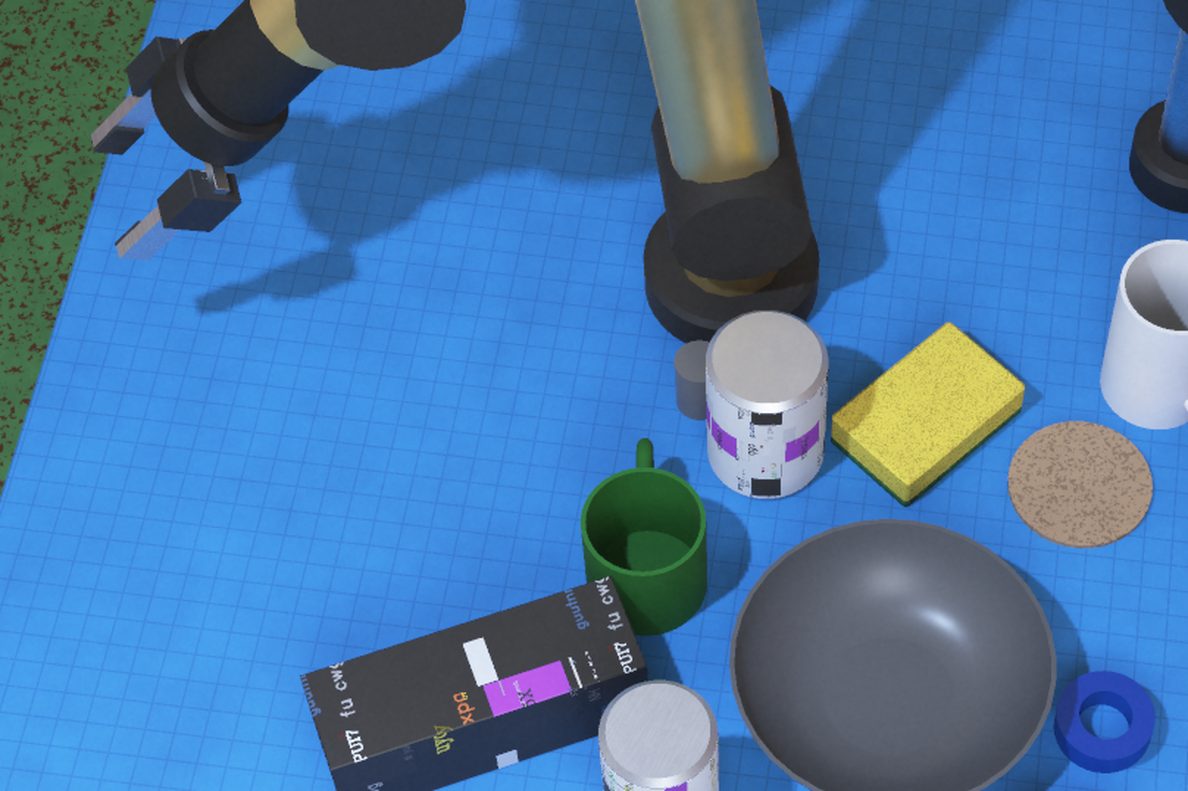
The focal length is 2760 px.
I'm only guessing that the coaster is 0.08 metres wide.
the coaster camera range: 1.75 metres
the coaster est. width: 0.09 metres
